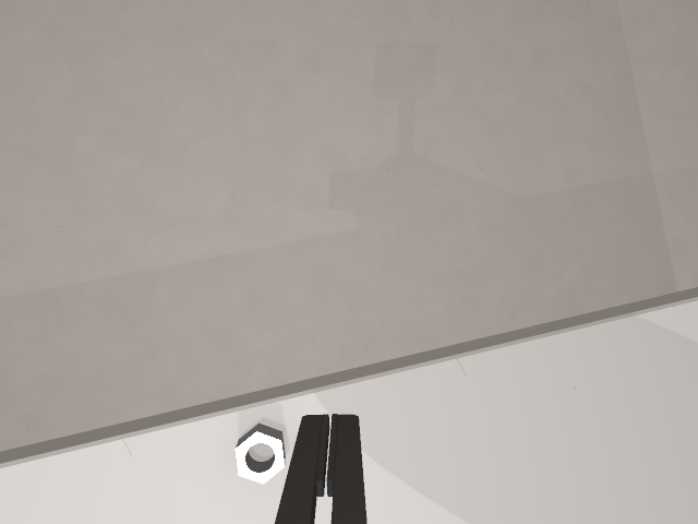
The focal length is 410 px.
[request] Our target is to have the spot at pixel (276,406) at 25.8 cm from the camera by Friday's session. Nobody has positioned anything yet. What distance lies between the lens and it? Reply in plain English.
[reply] About 24.5 cm.
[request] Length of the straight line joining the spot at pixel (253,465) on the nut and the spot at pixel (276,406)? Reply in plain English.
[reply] Around 3.4 cm.
